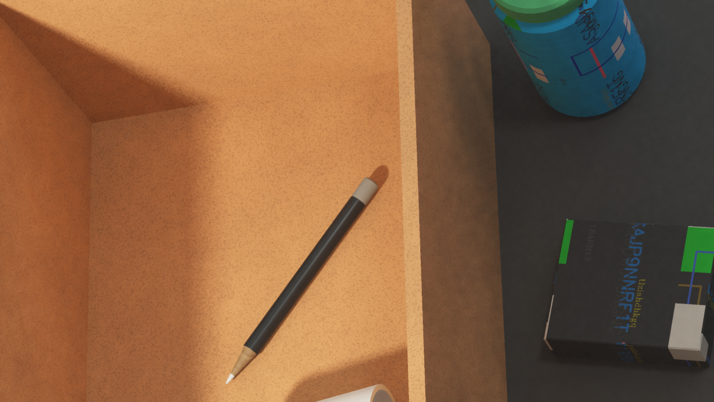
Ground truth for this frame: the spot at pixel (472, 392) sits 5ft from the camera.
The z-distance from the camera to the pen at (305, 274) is 5ft.
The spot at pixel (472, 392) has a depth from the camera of 5ft.
